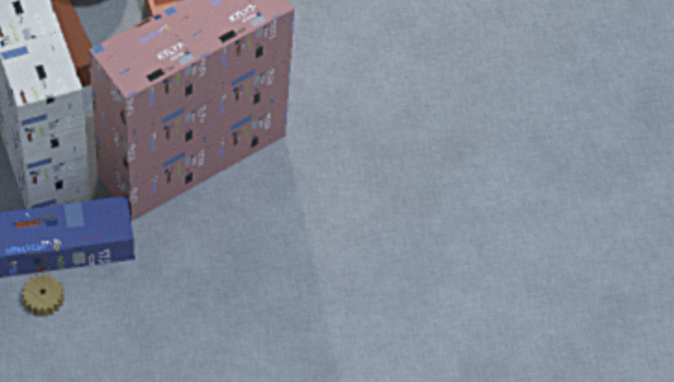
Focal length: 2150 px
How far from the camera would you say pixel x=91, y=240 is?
1.86 metres.
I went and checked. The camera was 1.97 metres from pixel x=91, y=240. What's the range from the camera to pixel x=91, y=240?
1.97 metres.
